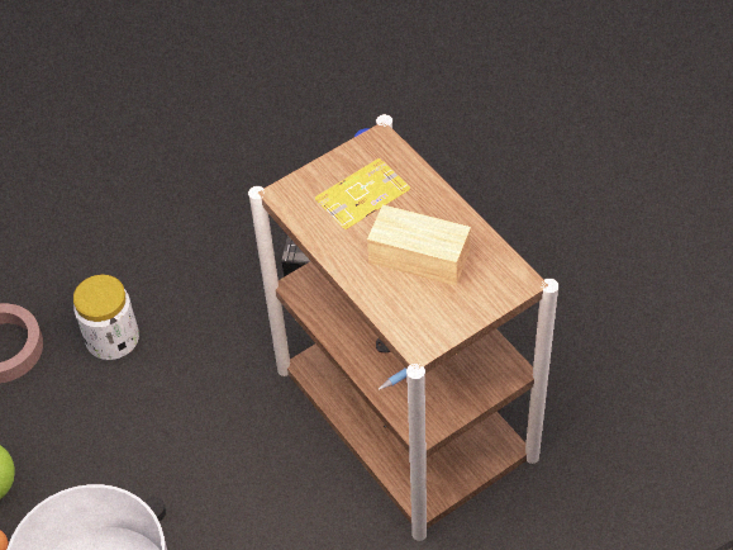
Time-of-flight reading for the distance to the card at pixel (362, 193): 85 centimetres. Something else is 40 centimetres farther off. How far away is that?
125 centimetres

